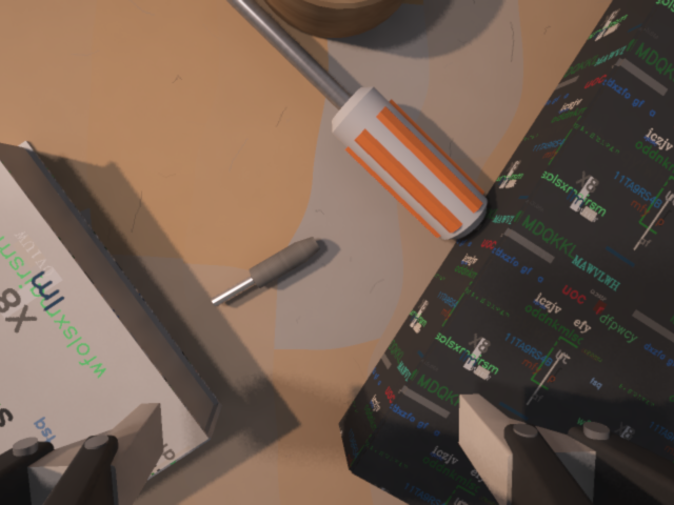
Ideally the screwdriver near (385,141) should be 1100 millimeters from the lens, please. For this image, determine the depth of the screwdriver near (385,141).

134 millimeters

